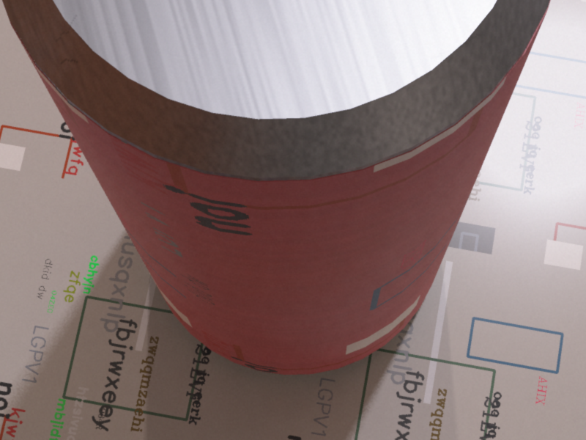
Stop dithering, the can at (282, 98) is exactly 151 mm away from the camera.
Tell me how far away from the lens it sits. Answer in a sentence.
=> It's 151 mm.
